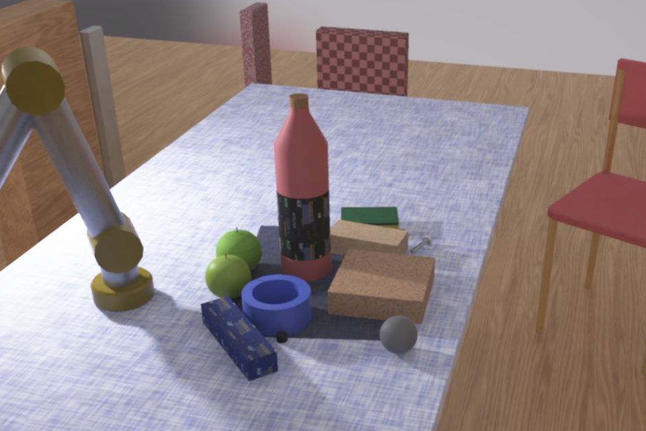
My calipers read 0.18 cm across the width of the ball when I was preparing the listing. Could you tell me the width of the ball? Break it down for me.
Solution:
0.18 cm can't be right, so I'll go by the picture.
Distance ≈ 120.1 cm
Edge pixels: (379, 334), (417, 334)
Span in the image = 417 - 379 = 38 px
Focal length ≈ 820 px
Physical span = distance * span in the image / focal length = 120.1 * 38 / 820 = 5.6 cm
